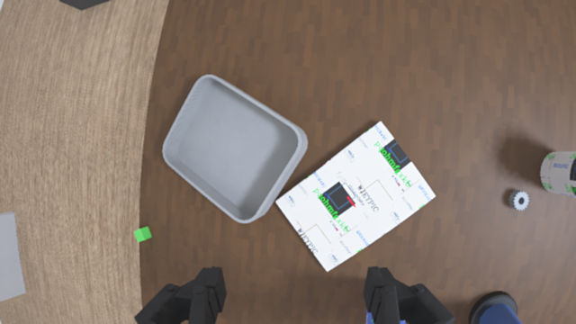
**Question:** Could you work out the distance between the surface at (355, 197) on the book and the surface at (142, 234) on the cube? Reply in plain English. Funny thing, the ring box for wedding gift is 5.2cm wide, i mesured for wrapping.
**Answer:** The vector from the surface at (355, 197) on the book to the surface at (142, 234) on the cube has a length of 41.4cm.

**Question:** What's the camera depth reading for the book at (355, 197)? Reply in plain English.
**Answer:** Measured from the camera, the book at (355, 197) is 42cm away.

